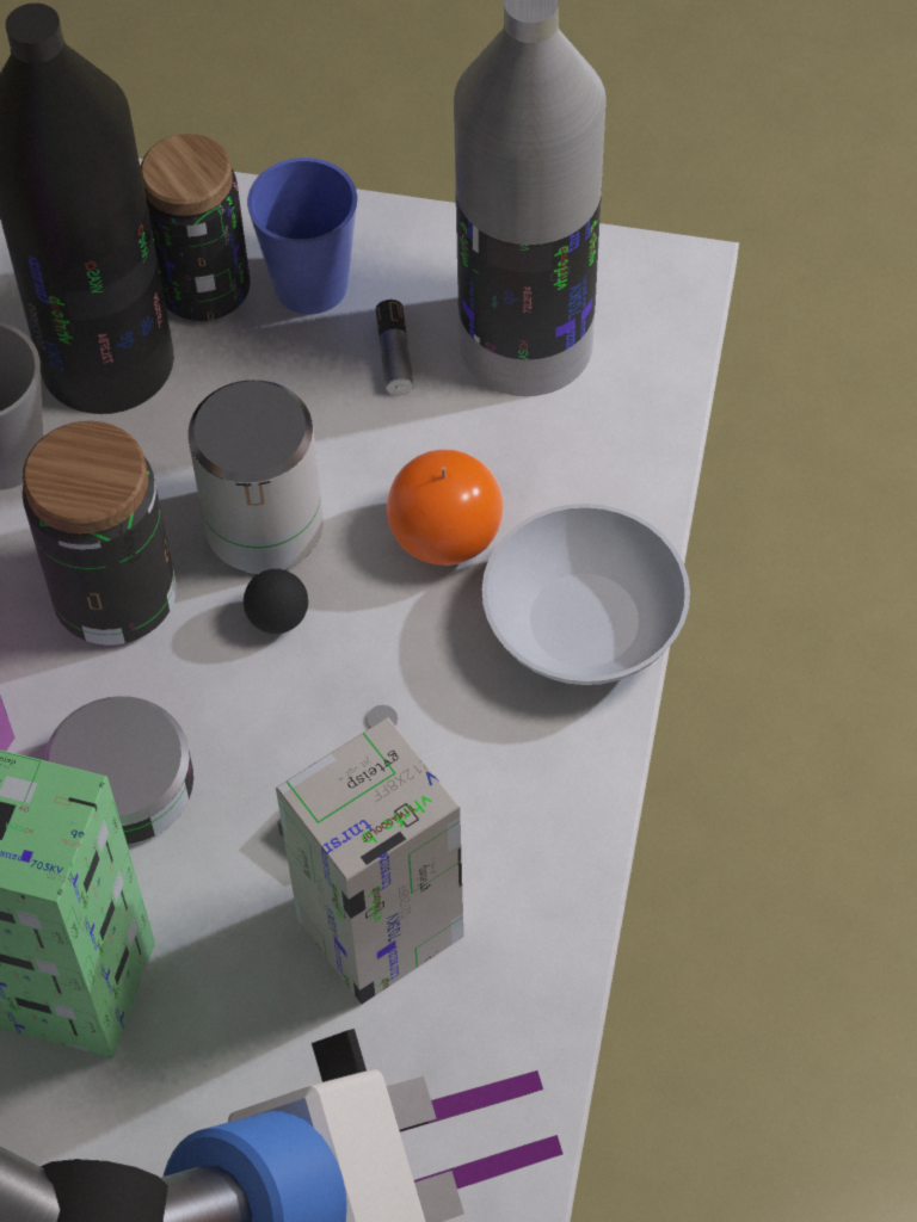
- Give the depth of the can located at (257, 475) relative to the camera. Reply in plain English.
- Roughly 1.5 meters from the viewpoint.
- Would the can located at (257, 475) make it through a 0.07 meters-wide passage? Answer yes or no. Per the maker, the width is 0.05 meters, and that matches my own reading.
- yes
